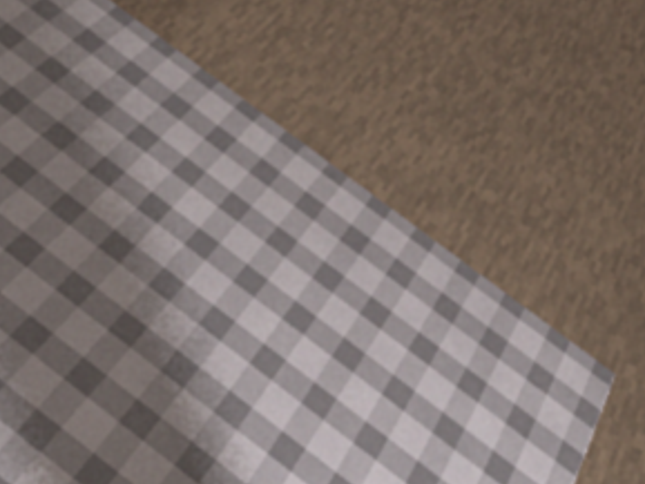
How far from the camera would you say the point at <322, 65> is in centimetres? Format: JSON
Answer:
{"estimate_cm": 149.2}
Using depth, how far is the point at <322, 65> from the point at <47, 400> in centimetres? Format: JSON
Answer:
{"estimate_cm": 130.7}
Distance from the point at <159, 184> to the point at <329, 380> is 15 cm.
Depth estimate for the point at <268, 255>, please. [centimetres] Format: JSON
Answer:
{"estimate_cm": 36.8}
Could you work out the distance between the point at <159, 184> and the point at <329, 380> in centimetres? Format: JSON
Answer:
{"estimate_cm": 15}
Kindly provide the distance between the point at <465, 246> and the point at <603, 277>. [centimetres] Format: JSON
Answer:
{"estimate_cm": 33.4}
